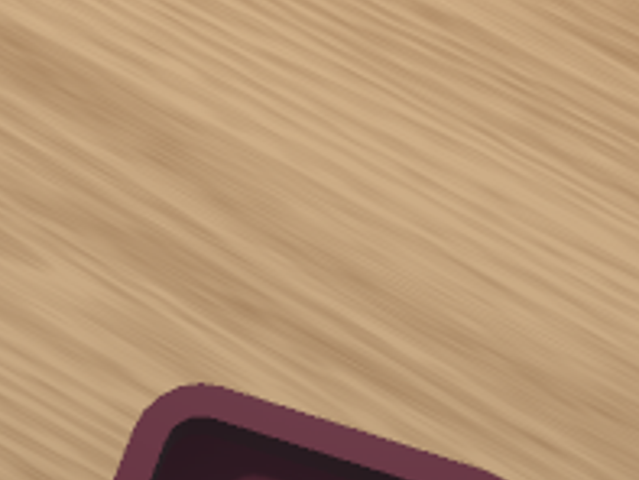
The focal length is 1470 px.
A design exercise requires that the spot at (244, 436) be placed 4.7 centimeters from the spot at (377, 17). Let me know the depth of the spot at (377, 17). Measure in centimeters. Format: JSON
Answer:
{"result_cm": 29.3}
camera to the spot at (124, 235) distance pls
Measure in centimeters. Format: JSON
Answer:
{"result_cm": 27}
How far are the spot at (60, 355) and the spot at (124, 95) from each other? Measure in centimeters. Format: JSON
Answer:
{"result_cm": 5.2}
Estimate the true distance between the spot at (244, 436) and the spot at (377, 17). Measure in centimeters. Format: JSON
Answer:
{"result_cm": 9.2}
